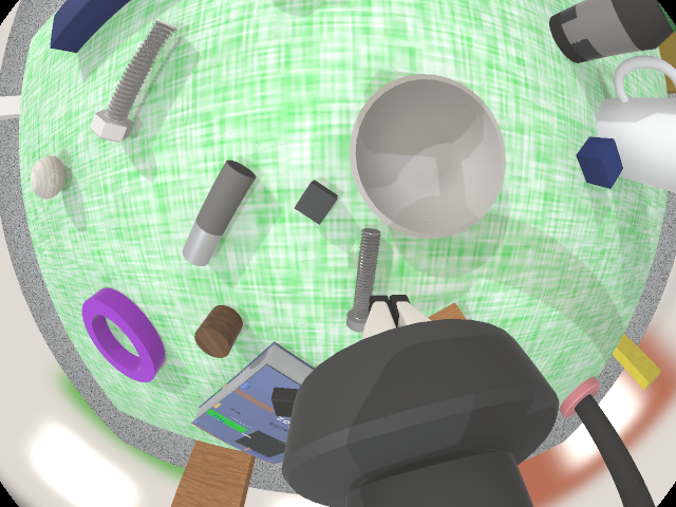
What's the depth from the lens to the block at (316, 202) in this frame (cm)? The block at (316, 202) is at a depth of 13.7 cm.
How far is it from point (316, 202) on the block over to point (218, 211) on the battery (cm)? Going straight from point (316, 202) on the block to point (218, 211) on the battery covers 5.8 cm.
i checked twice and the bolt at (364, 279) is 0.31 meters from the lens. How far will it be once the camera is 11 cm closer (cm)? It works out to 20 cm.
